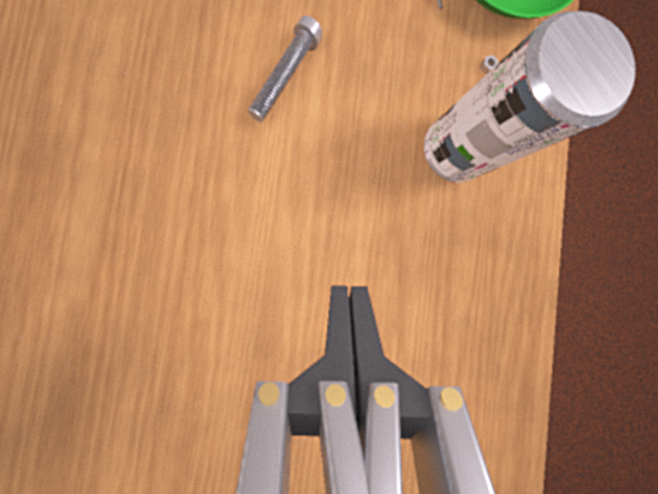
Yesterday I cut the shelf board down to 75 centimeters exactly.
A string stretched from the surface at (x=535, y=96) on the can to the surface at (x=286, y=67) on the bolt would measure 18 centimeters.
